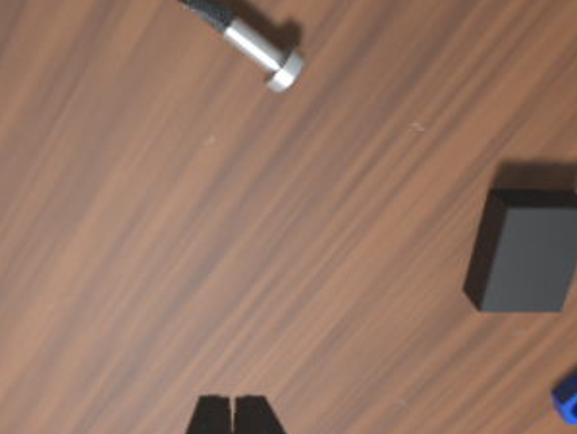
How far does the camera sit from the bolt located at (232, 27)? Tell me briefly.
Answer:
In camera coordinates, the bolt located at (232, 27) has a depth of 210mm.
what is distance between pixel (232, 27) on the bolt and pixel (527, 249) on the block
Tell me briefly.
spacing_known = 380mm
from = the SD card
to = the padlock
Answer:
Pixel (232, 27) on the bolt and pixel (527, 249) on the block are 133mm apart.
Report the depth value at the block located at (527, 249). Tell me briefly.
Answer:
The depth of the block located at (527, 249) is 256mm.
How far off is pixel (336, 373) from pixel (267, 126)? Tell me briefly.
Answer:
Measured point to point, pixel (267, 126) and pixel (336, 373) are 116mm apart.
